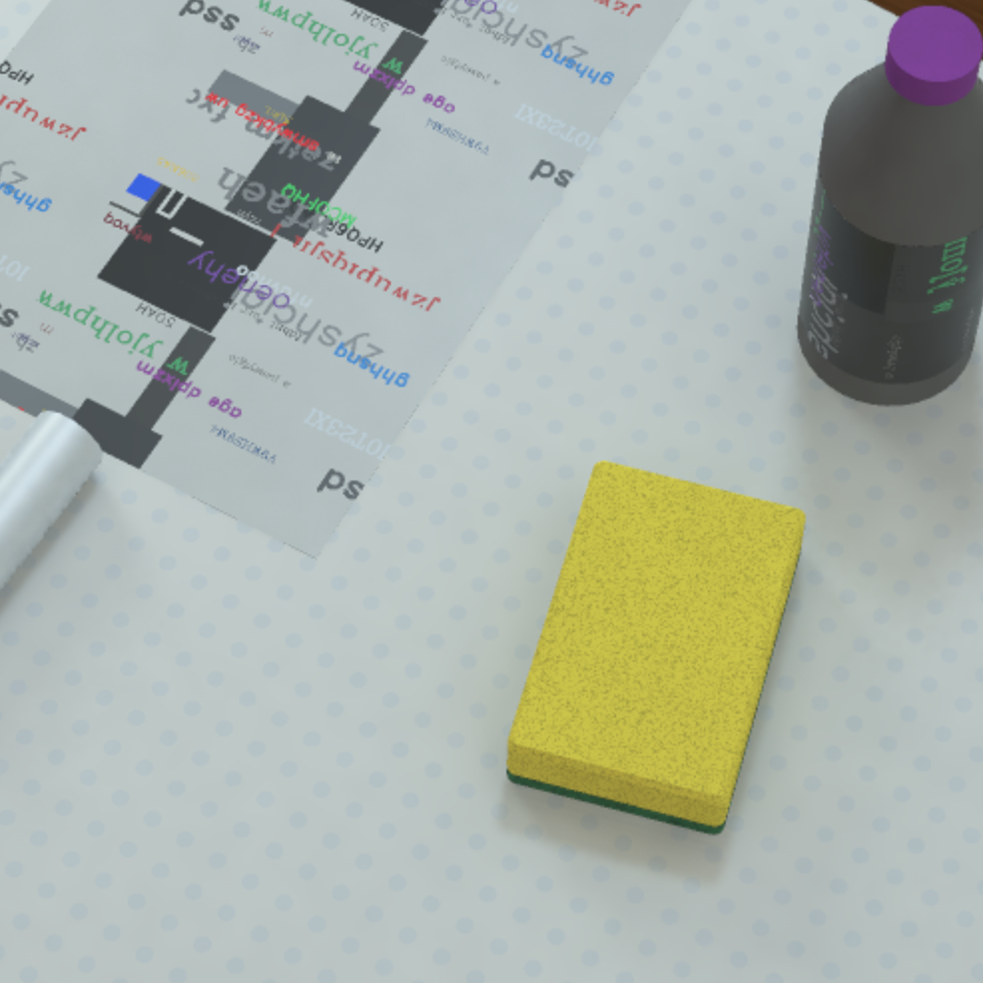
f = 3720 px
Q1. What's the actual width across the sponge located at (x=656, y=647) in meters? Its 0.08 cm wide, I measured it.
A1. 0.08 cm can't be right. It looks like about 0.08 meters.

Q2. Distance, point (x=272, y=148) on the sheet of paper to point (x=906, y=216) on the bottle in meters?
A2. Looks like 0.27 meters.

